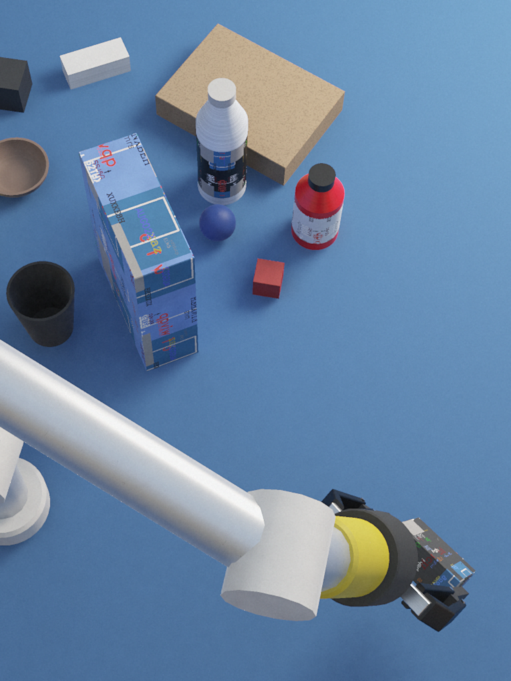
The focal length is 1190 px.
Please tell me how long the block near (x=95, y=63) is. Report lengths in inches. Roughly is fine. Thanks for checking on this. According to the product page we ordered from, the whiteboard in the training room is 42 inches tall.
3 inches
